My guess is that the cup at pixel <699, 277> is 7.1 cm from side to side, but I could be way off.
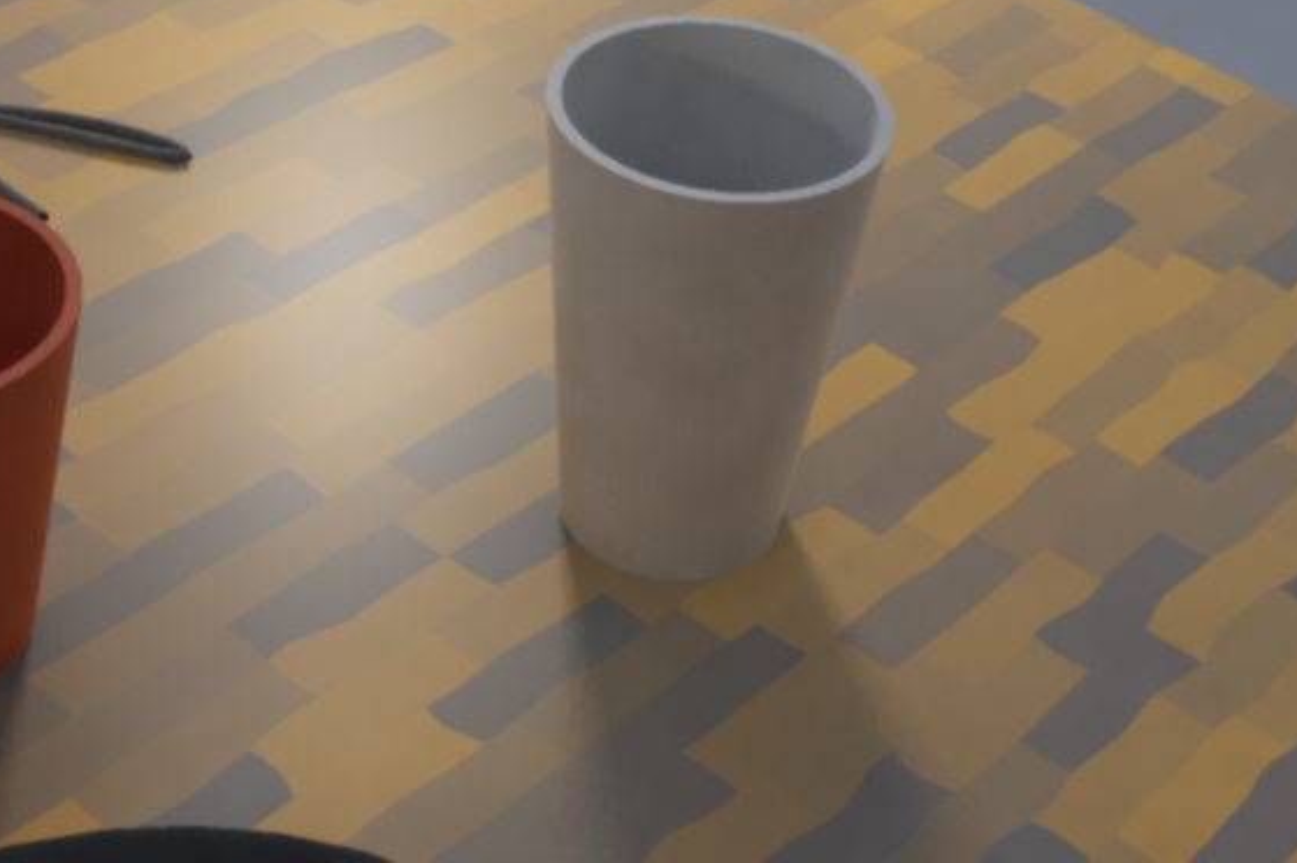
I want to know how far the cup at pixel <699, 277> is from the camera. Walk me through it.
Actual size ≈ 6.1 cm
Edges: (553, 298), (843, 298)
Size in the image = 843 - 553 = 290 px
Focal length ≈ 2760 px
Distance = focal length × actual size / size in the image = 2760 × 6.1 / 290 = 58.1 cm
